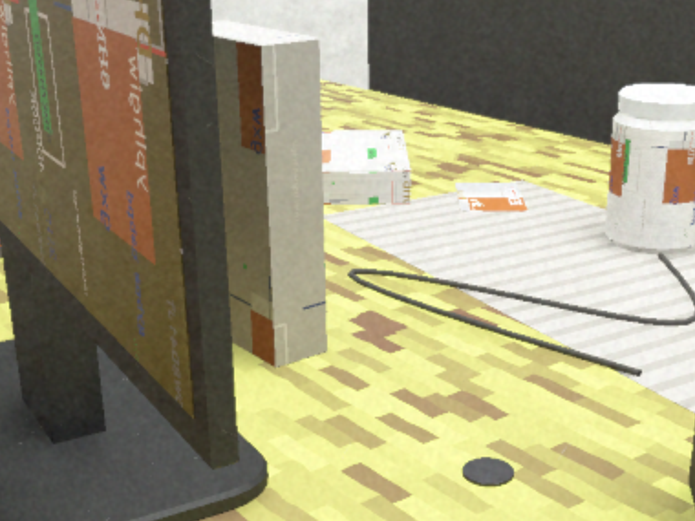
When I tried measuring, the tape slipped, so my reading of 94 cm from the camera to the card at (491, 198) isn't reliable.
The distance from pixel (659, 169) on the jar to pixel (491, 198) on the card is 19 cm.
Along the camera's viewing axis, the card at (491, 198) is 91 cm out.
